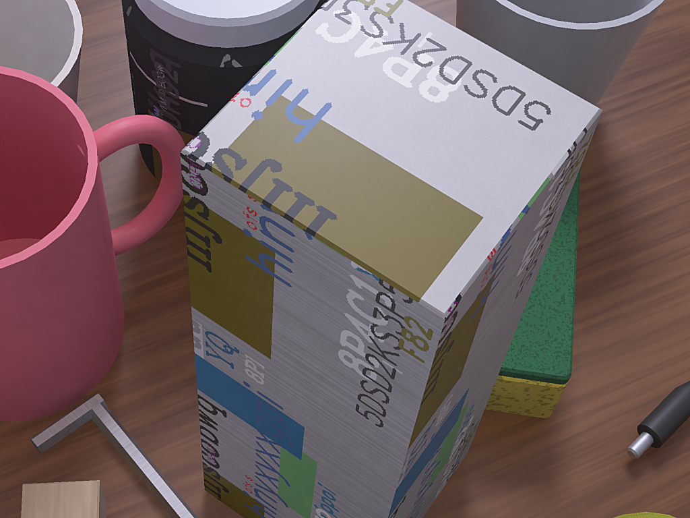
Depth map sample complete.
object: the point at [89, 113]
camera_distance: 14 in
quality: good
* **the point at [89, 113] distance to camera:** 14 in
